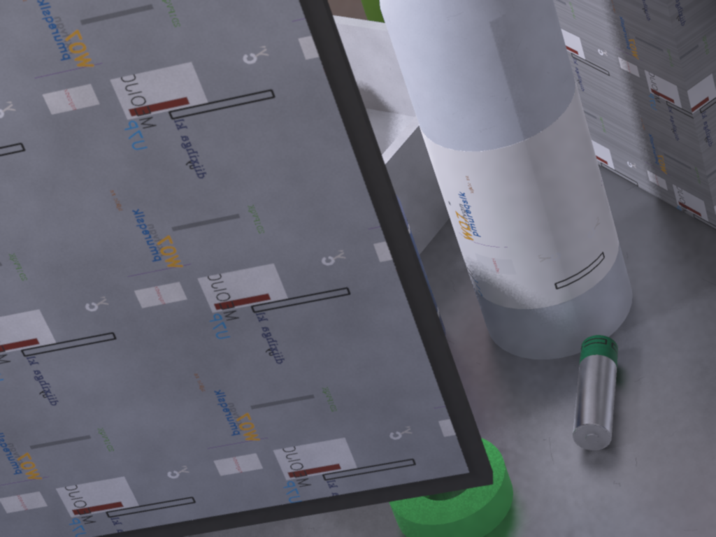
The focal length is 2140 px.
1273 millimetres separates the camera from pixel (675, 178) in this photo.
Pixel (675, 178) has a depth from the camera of 1273 millimetres.
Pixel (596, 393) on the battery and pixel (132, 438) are 288 millimetres apart.
